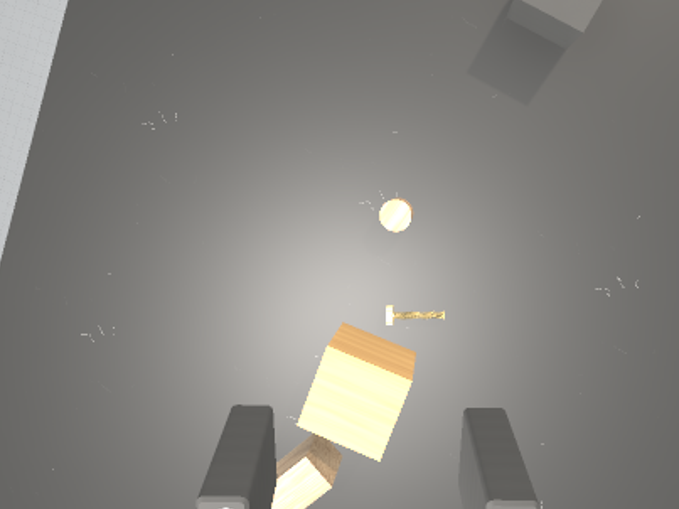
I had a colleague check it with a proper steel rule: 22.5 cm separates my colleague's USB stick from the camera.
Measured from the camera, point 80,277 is 45.7 cm away.
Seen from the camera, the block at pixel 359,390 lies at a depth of 36.7 cm.
